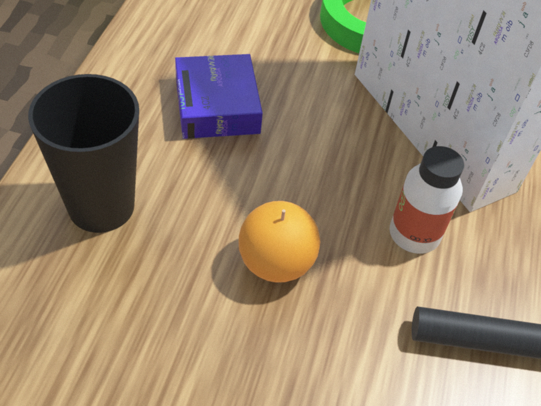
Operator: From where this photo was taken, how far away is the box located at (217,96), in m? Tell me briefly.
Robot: Depth: 0.635 meters.
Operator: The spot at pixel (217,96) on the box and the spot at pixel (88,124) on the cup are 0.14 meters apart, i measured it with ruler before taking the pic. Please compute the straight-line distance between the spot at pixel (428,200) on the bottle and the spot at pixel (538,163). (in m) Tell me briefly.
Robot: 0.192 meters
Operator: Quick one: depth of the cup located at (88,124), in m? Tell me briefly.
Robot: The camera is 0.605 meters from the cup located at (88,124).
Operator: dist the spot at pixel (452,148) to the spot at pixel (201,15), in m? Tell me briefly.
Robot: 0.329 meters
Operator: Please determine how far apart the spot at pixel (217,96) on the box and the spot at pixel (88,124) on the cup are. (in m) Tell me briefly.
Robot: No need to estimate: it's 0.14 meters.
